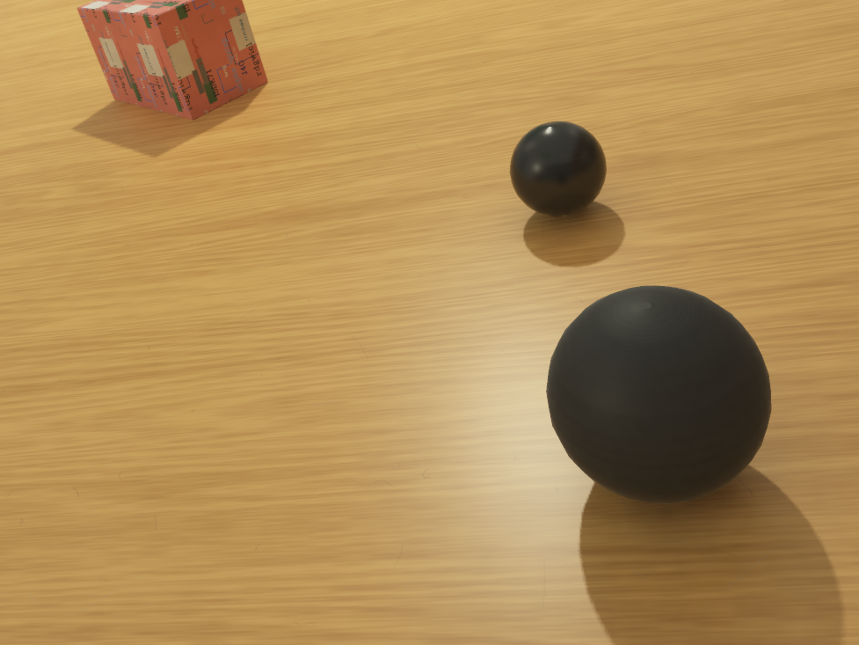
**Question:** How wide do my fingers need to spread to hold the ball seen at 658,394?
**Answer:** 54 mm

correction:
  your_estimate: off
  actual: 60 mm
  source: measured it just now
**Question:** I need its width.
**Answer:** 60 mm

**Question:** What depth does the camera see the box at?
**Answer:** 644 mm

